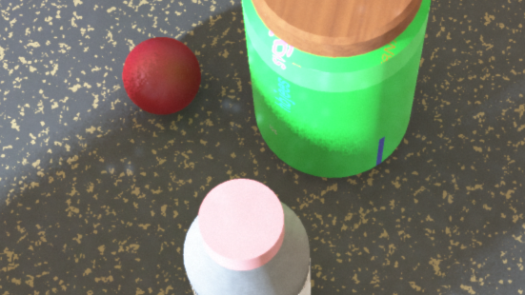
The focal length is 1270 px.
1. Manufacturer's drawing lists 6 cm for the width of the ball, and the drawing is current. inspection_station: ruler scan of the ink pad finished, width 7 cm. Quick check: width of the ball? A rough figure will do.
6 cm
